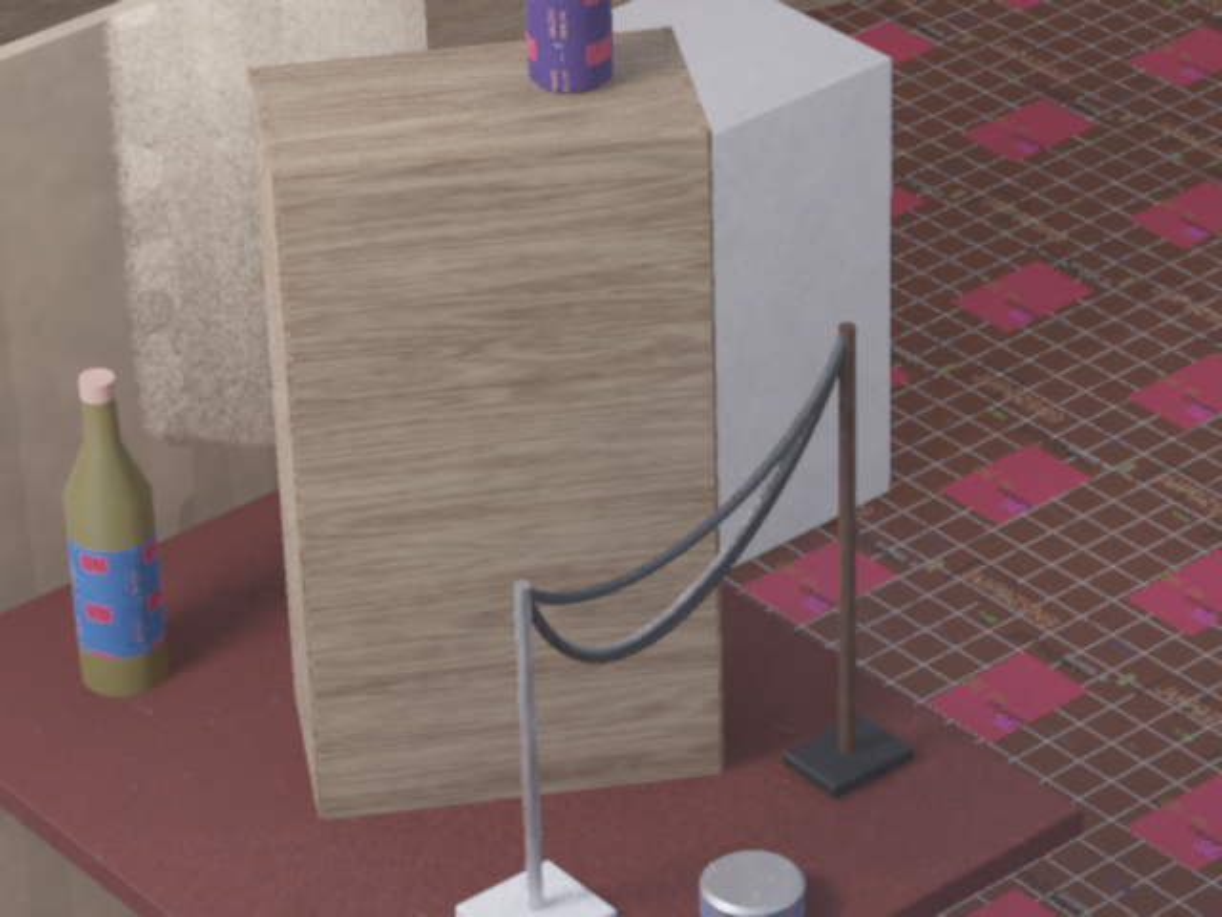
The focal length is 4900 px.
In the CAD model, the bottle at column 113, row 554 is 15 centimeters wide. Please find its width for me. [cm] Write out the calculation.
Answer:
Physical span = 15.0 cm (given)
No estimate is needed, so the answer is 15.0 cm.
